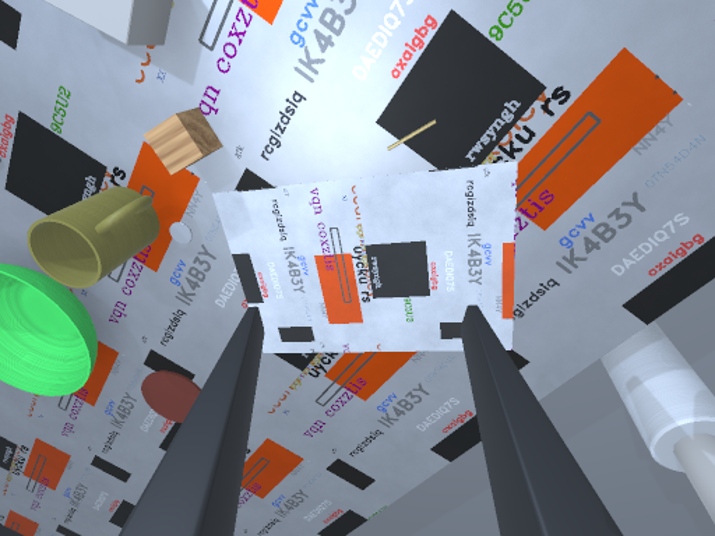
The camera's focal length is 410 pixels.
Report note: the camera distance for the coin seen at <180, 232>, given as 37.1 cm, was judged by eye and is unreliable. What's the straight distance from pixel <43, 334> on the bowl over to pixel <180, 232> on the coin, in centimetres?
28.8
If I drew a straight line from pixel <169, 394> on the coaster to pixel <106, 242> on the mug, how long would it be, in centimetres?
28.7
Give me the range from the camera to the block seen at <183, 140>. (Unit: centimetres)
35.8
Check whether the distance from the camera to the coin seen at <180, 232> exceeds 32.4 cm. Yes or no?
yes
